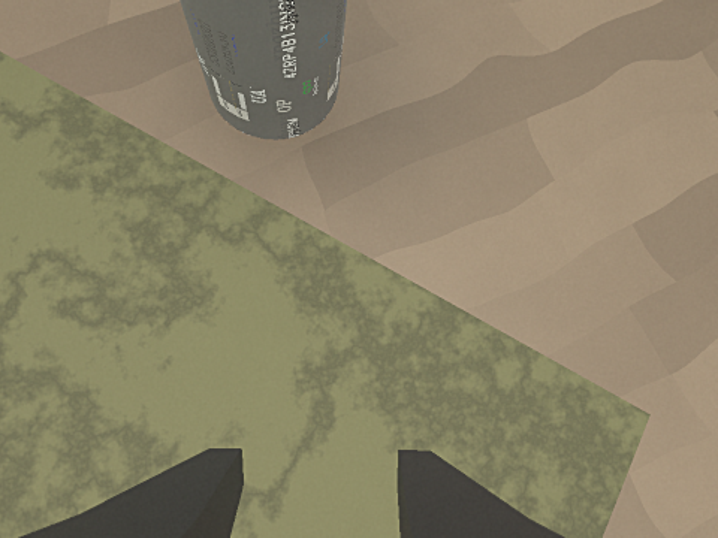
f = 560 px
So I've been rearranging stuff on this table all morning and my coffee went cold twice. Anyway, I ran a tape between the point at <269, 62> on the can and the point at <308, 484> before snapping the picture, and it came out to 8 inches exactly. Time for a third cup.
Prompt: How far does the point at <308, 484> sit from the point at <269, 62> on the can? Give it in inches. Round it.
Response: 8 inches

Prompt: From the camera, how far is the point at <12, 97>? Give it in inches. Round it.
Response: About 12 inches

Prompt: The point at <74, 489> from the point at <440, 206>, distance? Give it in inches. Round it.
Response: About 9 inches

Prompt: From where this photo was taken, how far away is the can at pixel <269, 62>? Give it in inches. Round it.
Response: About 10 inches

